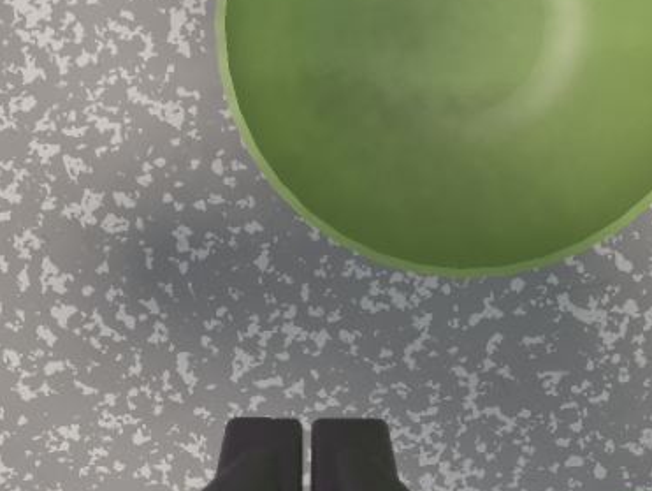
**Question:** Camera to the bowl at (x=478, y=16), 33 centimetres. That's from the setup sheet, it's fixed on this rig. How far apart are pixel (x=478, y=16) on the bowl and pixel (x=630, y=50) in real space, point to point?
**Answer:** It comes to 6 centimetres.

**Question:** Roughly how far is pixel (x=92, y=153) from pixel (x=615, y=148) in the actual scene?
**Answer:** I get 21.8 centimetres.

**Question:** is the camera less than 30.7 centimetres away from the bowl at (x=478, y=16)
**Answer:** no

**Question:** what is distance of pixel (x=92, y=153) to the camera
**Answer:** 35 centimetres.

